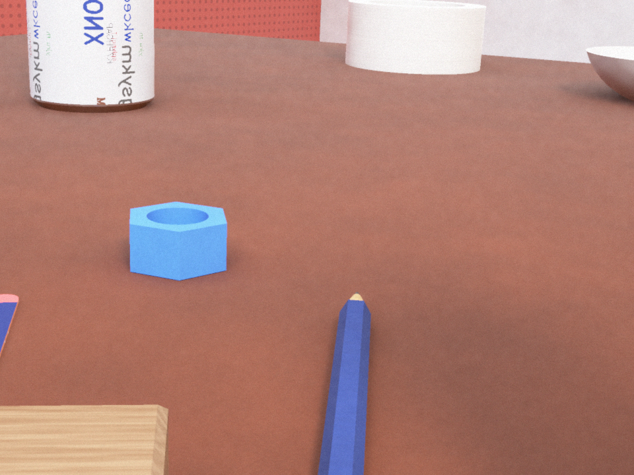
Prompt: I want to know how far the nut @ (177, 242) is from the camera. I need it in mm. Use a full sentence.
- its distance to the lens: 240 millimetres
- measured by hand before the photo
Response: The nut @ (177, 242) is at a depth of 240 millimetres.

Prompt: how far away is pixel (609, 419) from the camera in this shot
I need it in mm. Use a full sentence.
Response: Pixel (609, 419) has a depth from the camera of 181 millimetres.

